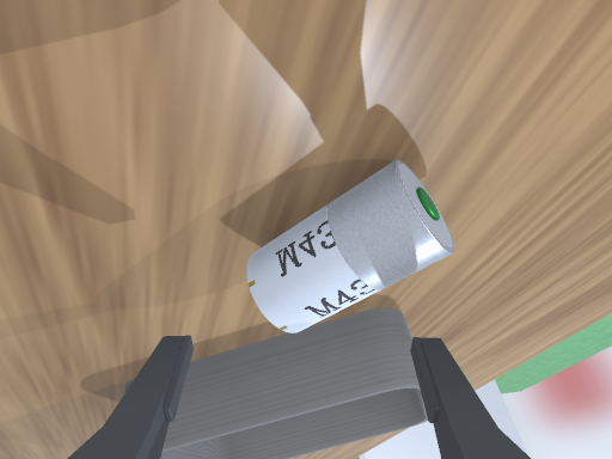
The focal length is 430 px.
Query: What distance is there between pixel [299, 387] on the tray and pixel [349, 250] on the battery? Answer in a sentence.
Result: The direct distance between pixel [299, 387] on the tray and pixel [349, 250] on the battery works out to 11.7 cm.
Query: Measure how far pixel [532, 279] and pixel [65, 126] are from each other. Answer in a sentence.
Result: The segment joining pixel [532, 279] and pixel [65, 126] has a length of 23.1 cm.
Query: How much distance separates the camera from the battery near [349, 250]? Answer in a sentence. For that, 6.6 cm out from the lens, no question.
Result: The battery near [349, 250] sits 6.6 cm from the camera.
